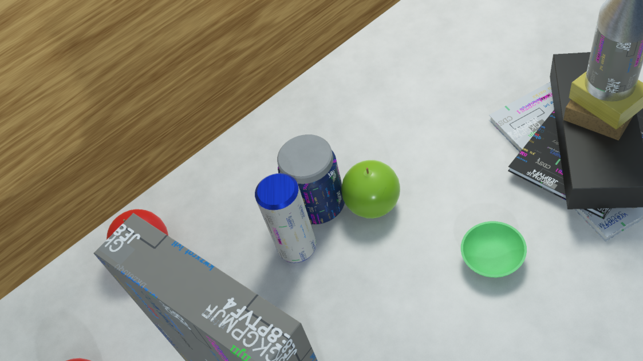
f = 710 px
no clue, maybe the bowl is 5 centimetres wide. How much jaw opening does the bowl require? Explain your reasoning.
Distance ≈ 88.7 cm
Endpoints: (461, 249), (526, 249)
Size in the image = 526 − 461 = 65 px
Physical size = distance × size in the image / focal length = 88.7 × 65 / 710 = 8.1 cm
